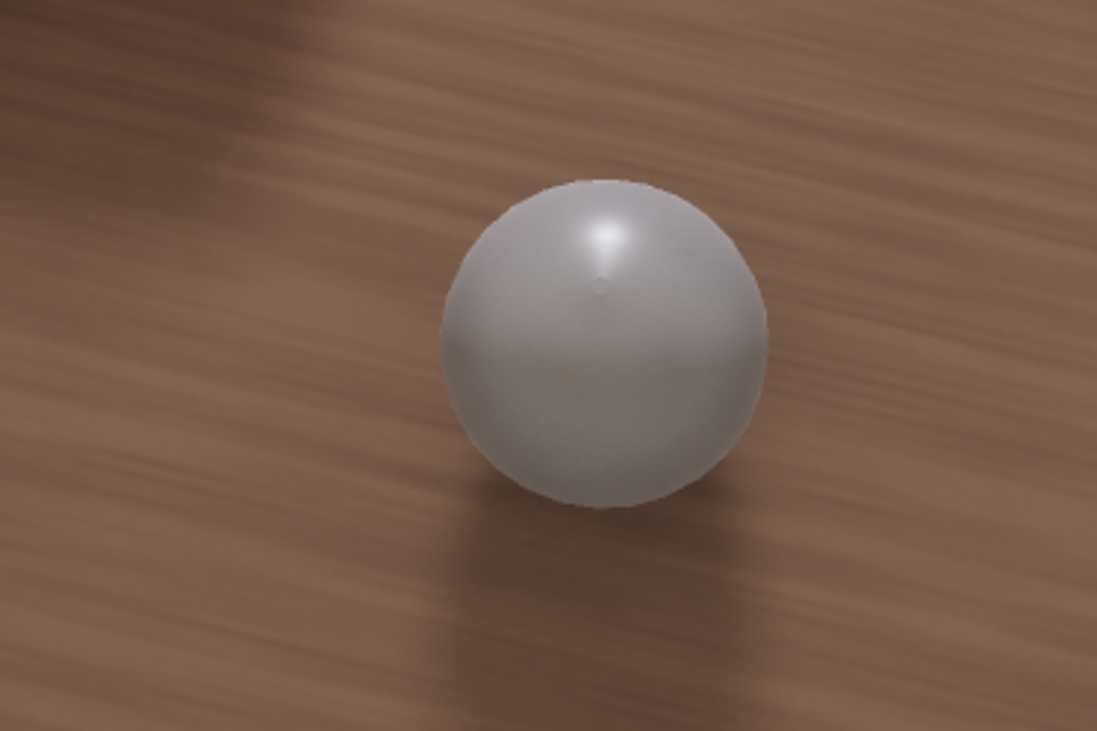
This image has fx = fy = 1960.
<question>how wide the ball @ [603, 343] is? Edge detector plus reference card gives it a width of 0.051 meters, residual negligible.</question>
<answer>0.051 meters</answer>
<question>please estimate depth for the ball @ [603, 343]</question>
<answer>about 0.291 meters</answer>
